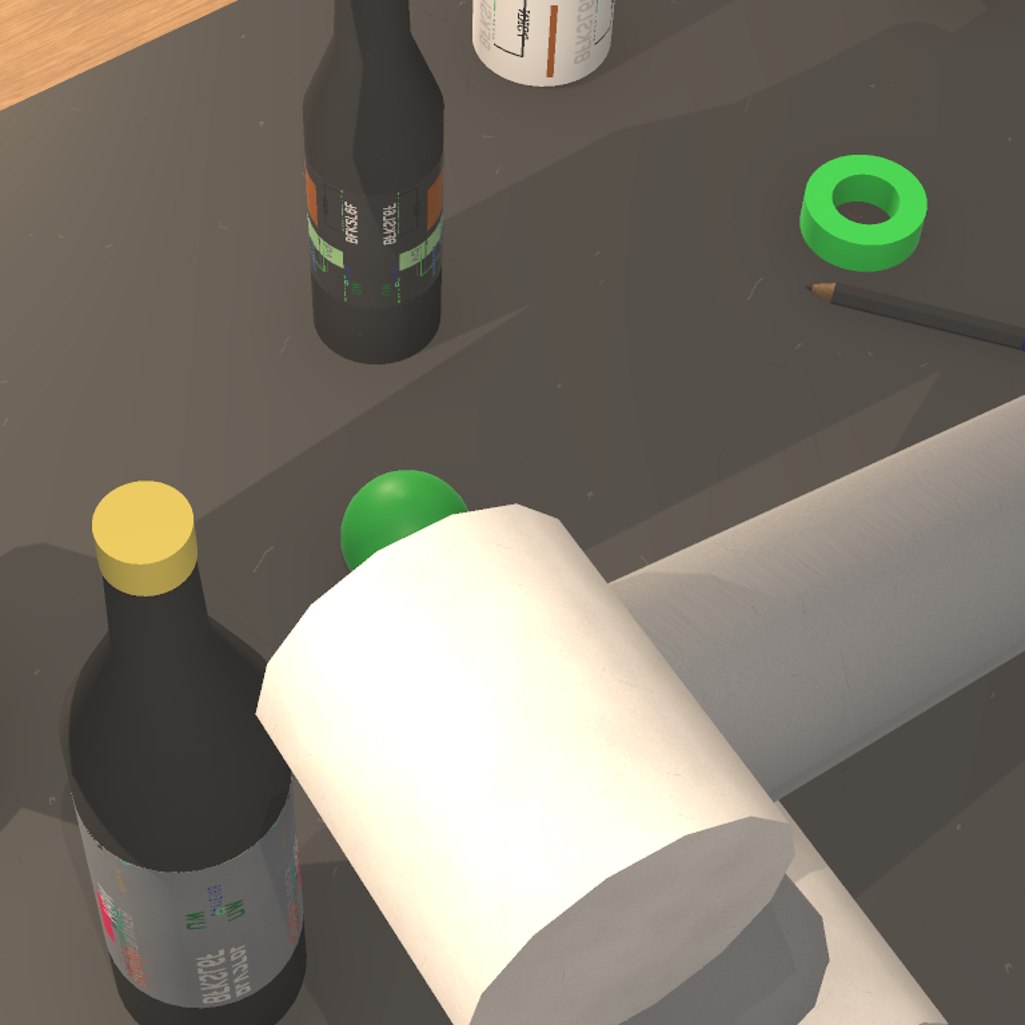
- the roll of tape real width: 6 centimetres
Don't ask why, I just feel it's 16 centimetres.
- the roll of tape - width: 6 centimetres
